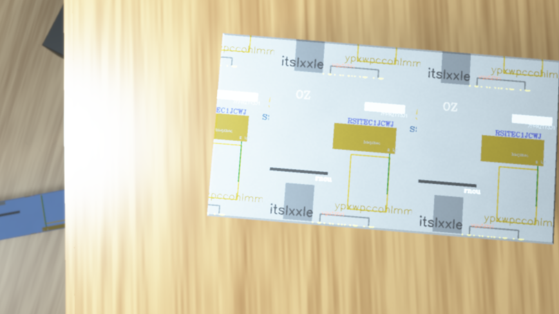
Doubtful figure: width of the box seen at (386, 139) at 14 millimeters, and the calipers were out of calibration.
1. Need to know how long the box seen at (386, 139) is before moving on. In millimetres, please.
130 millimeters
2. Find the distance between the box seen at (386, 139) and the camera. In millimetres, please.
341 millimeters
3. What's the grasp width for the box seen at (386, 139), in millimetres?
70 millimeters
